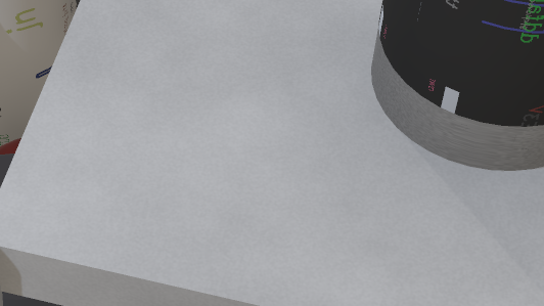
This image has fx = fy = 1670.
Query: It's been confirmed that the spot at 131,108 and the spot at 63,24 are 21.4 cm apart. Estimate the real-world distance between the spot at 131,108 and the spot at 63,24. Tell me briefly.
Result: I get 21.4 cm.
